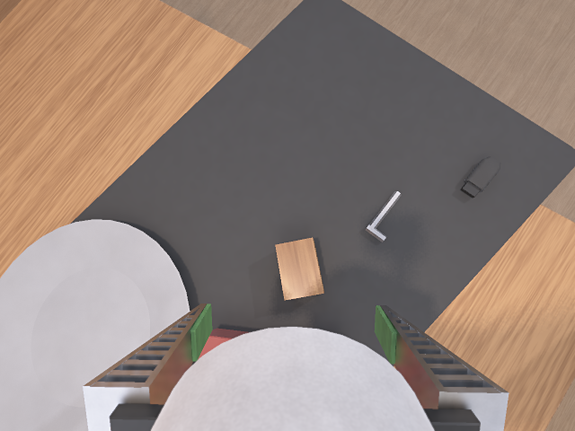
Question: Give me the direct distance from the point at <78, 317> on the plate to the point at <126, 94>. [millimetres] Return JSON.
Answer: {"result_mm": 271}

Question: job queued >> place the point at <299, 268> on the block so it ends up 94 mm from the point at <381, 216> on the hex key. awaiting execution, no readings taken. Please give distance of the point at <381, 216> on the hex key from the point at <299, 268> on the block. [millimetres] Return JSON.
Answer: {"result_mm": 96}

